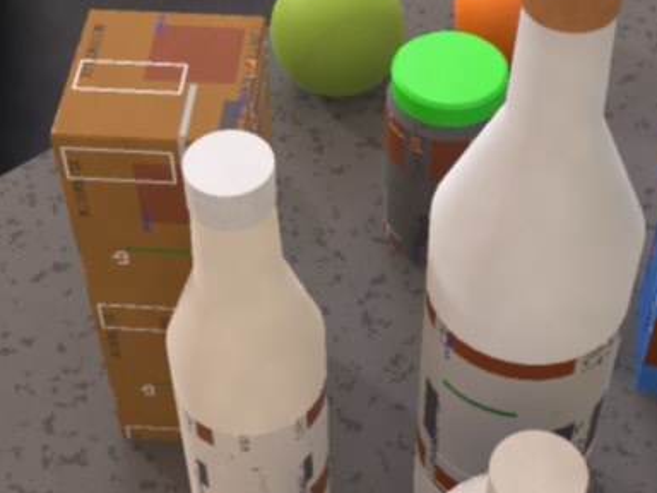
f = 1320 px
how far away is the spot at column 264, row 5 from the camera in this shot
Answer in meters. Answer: 2.21 meters
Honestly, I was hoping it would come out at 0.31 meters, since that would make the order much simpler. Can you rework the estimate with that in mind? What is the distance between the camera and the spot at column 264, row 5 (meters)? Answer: 2.21 meters
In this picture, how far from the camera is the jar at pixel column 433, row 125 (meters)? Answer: 0.62 meters
